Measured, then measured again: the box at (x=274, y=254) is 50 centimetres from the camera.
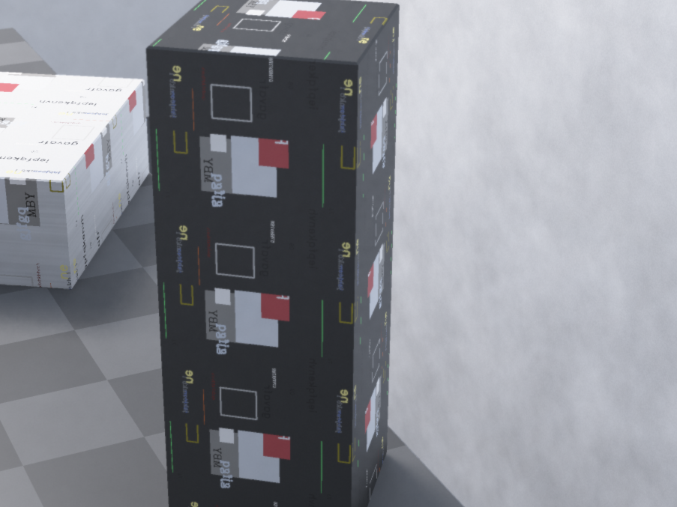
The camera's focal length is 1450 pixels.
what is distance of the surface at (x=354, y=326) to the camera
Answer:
50.5 centimetres
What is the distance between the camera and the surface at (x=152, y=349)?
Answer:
69.1 centimetres
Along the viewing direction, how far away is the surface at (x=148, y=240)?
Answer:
80.2 centimetres
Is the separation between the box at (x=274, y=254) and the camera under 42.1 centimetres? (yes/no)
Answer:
no
